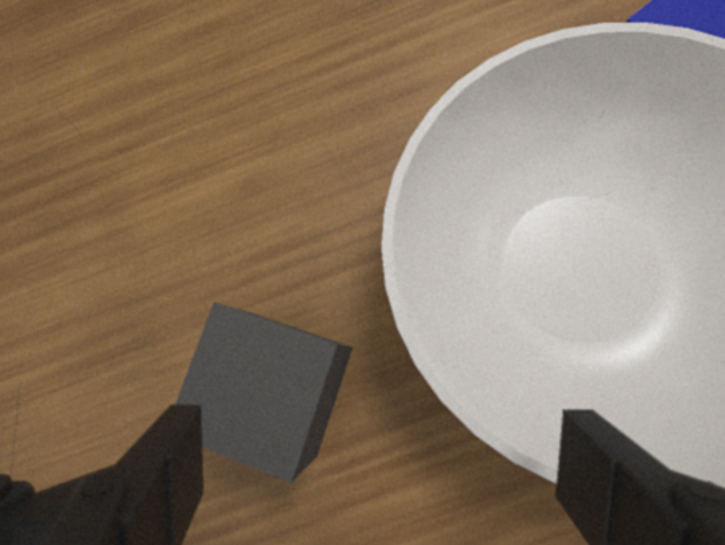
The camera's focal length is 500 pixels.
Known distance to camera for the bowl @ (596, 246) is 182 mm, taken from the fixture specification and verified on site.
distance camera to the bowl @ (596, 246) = 182 mm
